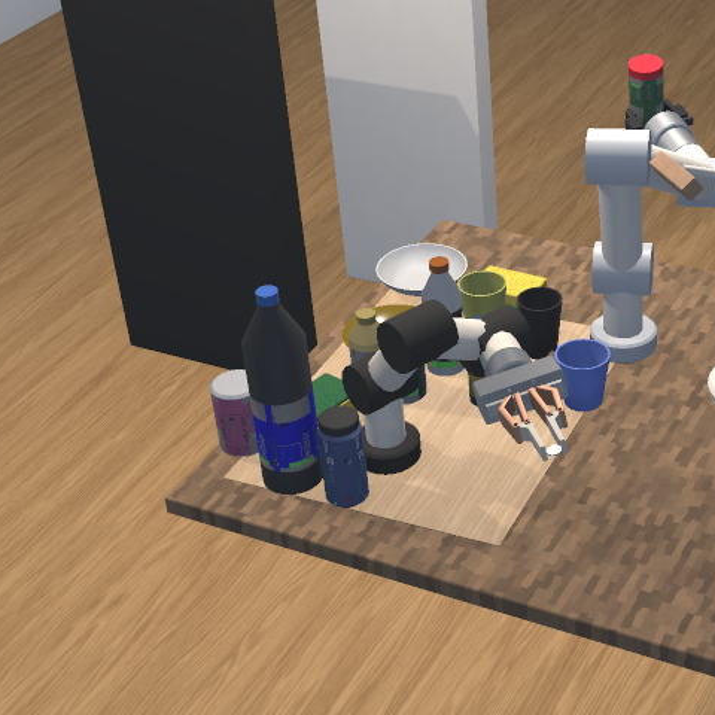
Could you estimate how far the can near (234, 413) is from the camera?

Estimated at 8 ft.

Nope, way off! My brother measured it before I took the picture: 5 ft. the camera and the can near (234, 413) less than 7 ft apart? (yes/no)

yes

